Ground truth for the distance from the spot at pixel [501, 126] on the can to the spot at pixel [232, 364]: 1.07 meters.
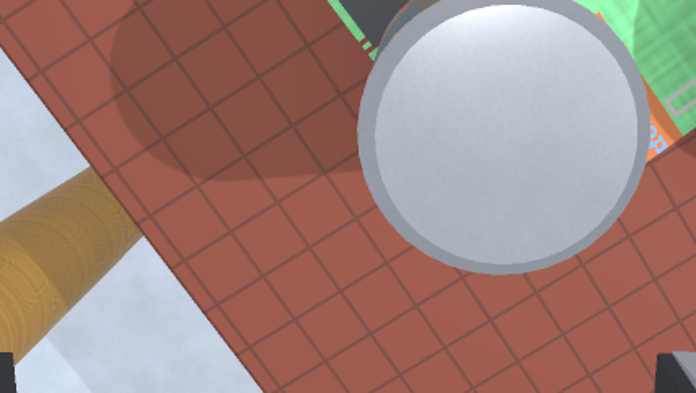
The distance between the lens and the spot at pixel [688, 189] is 0.35 meters.
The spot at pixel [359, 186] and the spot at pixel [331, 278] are 0.04 meters apart.
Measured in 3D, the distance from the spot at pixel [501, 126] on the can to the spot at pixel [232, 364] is 1.07 meters.
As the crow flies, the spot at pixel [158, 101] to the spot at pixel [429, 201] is 0.18 meters.
